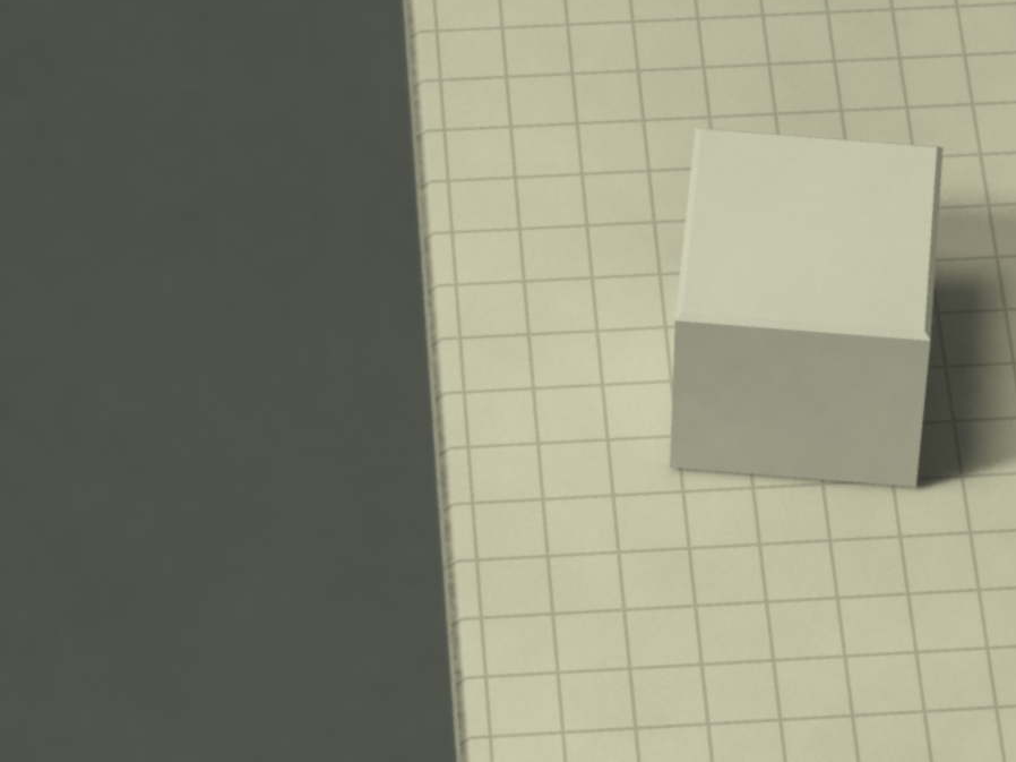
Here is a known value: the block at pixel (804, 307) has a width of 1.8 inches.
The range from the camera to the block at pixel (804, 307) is 37.3 inches.
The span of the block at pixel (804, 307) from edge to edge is 1.8 inches.
